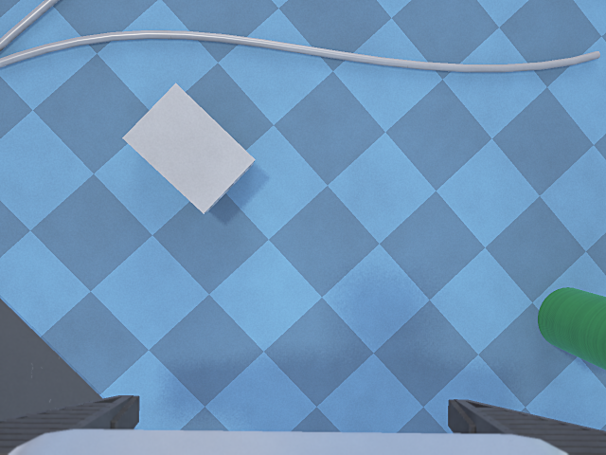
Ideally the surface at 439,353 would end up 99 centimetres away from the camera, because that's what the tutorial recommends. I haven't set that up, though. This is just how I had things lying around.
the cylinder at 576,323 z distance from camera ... 27 centimetres.
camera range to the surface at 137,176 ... 28 centimetres.
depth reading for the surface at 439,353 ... 30 centimetres.
